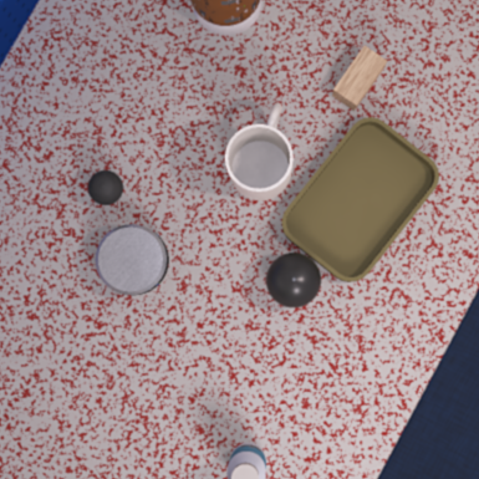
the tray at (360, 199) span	18.4 cm
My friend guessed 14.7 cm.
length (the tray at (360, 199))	18.4 cm
